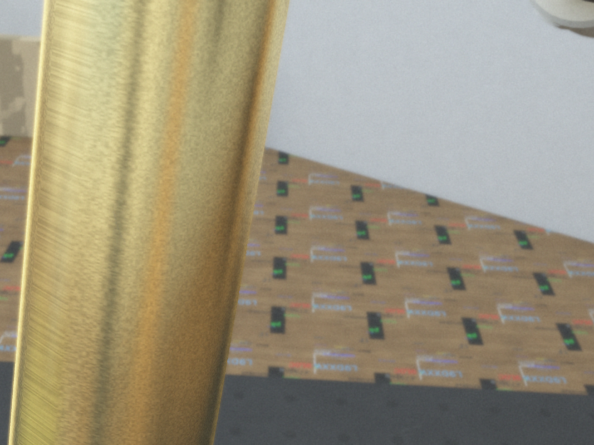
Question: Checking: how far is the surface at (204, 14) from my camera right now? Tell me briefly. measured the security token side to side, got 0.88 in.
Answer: Close to 5.6 in.

